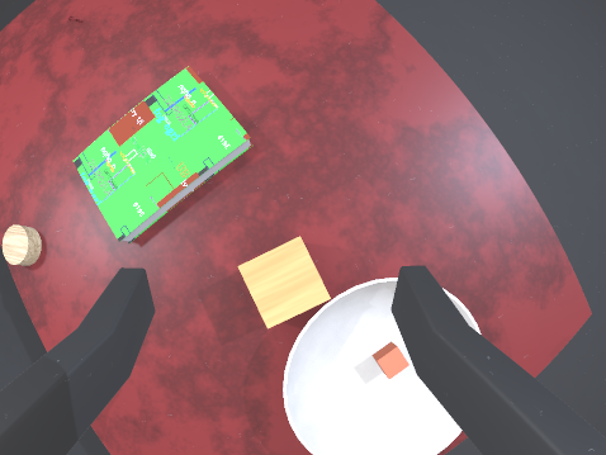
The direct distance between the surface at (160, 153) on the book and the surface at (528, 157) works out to 1.429m.
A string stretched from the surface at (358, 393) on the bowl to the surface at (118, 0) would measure 0.597m.
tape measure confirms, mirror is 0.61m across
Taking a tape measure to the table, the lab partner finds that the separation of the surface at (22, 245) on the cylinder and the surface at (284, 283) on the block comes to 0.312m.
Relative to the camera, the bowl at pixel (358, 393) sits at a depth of 0.33m.
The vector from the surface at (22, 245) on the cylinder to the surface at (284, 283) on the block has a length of 0.312m.
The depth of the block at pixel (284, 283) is 0.289m.
